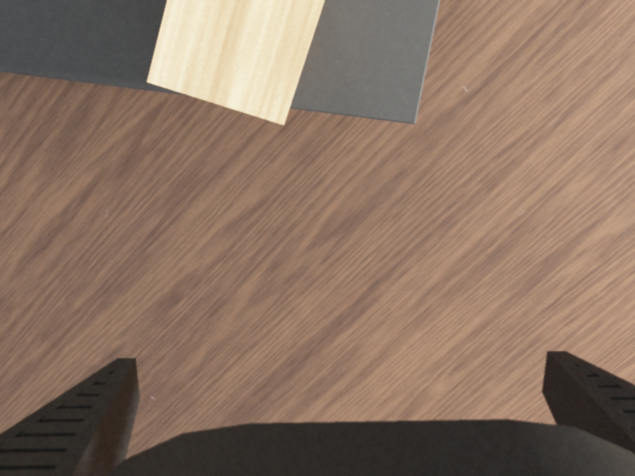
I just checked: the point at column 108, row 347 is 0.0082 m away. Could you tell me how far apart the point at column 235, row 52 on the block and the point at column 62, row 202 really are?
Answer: Roughly 0.178 m.
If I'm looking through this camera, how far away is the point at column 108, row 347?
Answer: I think there's been a mix-up: it looks like 0.414 m, not 0.0082 m.
